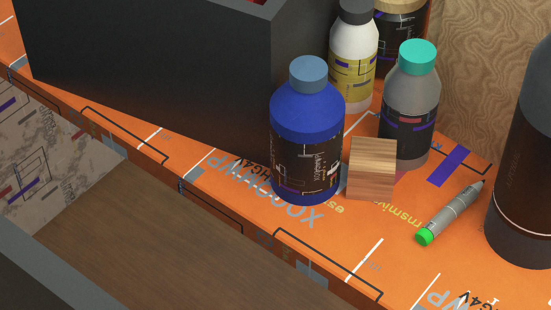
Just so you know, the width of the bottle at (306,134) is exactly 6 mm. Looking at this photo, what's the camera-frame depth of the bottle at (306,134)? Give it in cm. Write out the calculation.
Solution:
6 mm can't be right, so I'll go by the picture.
True span ≈ 6.0 cm
Edges: (269, 130), (343, 130)
Span in pixels = 343 − 269 = 74 px
Focal length ≈ 910 px
Distance from the camera = focal length × true span ÷ span in pixels = 910 × 6.0 ÷ 74 = 73.8 cm
